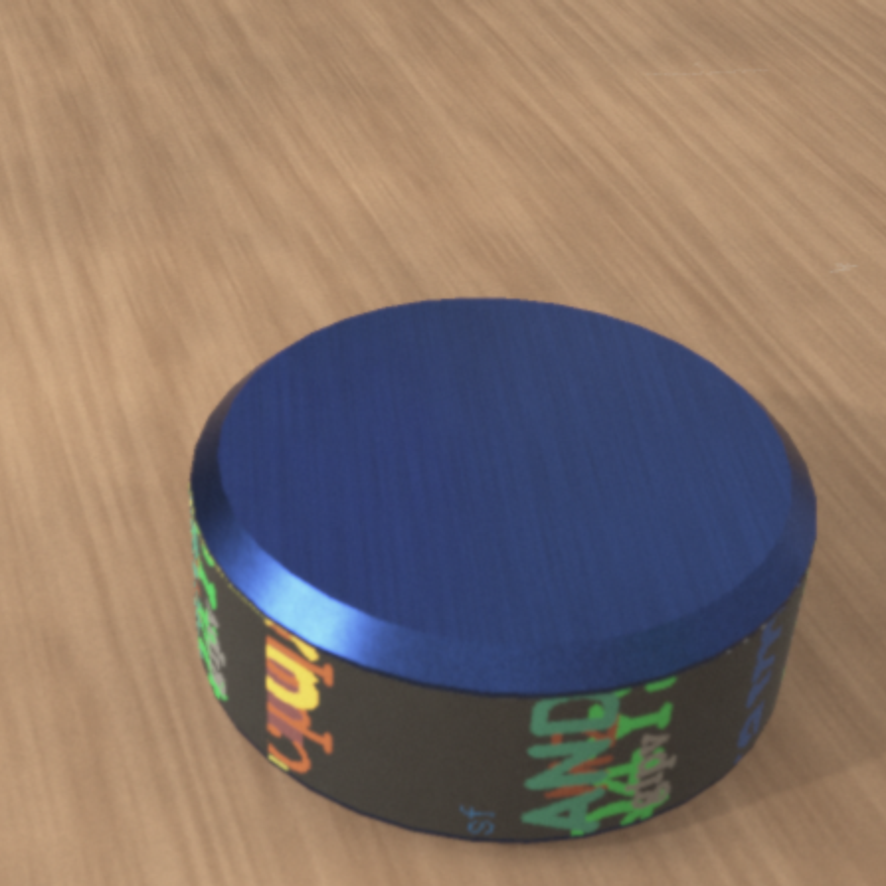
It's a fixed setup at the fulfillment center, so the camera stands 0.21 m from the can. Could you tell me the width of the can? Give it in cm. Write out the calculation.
Depth = 21.0 cm (from the question)
Edges: (194, 570), (807, 570)
Apparent size = 807 - 194 = 613 px
Focal length: about 1710 px
Actual size = depth * apparent size / focal length = 21.0 * 613 / 1710 = 7.5 cm
